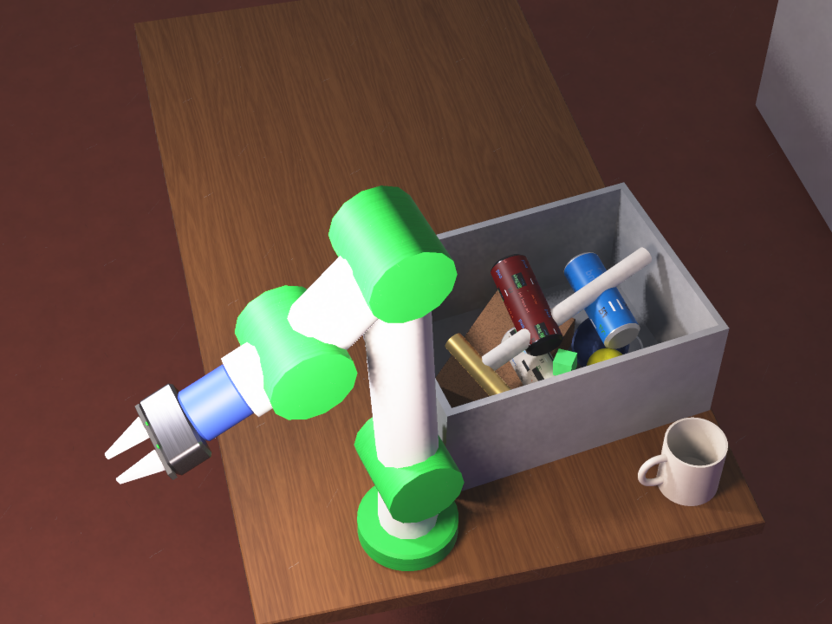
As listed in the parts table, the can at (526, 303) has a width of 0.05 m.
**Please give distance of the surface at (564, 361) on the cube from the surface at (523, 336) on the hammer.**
~0.06 m

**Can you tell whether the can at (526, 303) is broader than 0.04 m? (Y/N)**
Y

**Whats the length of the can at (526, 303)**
~0.14 m

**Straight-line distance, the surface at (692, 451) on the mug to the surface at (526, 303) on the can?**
~0.29 m

